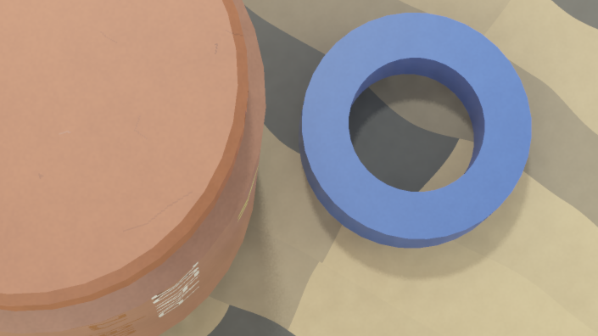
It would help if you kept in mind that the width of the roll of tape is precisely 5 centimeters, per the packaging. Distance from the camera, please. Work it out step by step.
Real size = 5.0 cm (from the question)
Endpoints: (302, 108), (527, 153)
Size in the image = sqrt((527 - 302)^2 + (153 - 108)^2) = 229 px
Focal length ≈ 1860 px
Distance from the camera = focal length * real size / size in the image = 1860 * 5.0 / 229 = 40.6 cm
